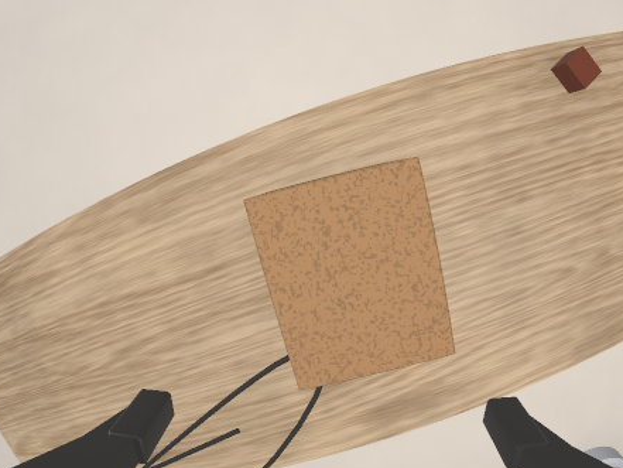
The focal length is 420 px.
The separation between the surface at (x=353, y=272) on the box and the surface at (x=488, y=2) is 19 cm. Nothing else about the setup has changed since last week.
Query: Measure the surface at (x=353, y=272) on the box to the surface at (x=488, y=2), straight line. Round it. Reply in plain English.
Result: The surface at (x=353, y=272) on the box and the surface at (x=488, y=2) are 19 cm apart.
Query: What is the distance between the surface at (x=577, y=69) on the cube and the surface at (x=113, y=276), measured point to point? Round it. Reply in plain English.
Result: The surface at (x=577, y=69) on the cube and the surface at (x=113, y=276) are 31 cm apart.
